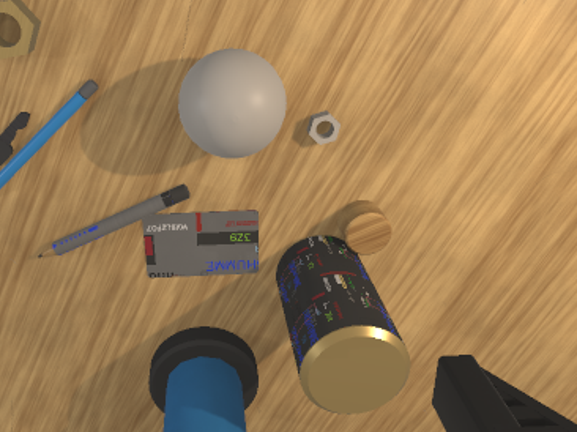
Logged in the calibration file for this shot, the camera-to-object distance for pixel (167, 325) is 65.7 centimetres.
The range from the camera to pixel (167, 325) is 65.7 centimetres.
